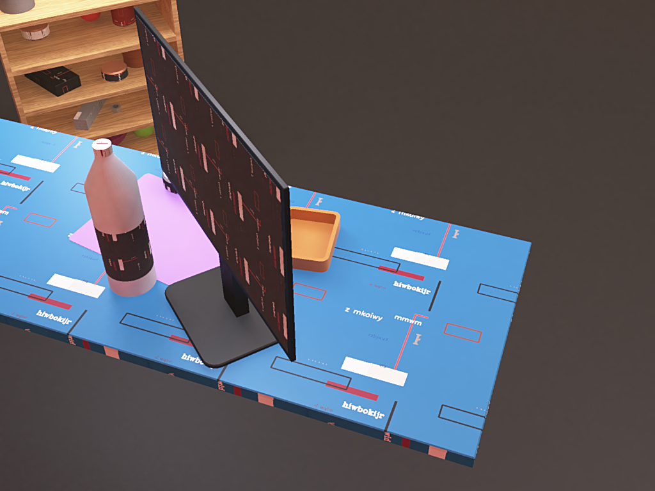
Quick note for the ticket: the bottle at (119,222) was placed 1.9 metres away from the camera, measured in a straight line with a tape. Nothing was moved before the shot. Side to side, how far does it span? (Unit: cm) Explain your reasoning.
Depth = 190.0 cm (given)
Opposite edges: (93, 223), (143, 211)
Apparent size = √((143 - 93)² + (223 - 211)²) = 51 px
Focal length ≈ 810 px
Real size = depth × apparent size / focal length = 190.0 × 51 / 810 = 12.0 cm
